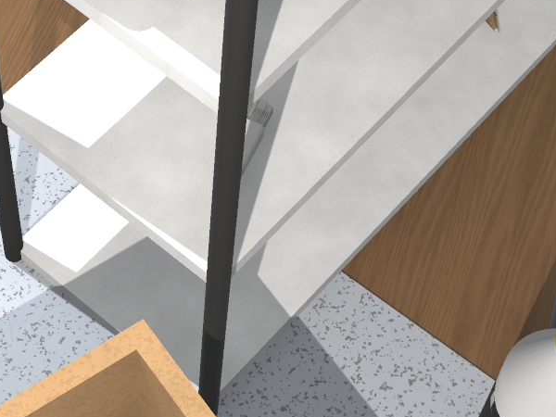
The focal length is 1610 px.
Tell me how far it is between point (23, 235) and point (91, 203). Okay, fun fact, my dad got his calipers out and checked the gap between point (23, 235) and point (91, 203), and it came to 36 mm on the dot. A straight line from point (23, 235) to point (91, 203) would be 36 mm long.
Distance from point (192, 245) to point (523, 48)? A straight line from point (523, 48) to point (192, 245) would be 275 mm long.
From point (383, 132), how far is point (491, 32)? A string stretched from point (383, 132) to point (491, 32) would measure 85 mm.
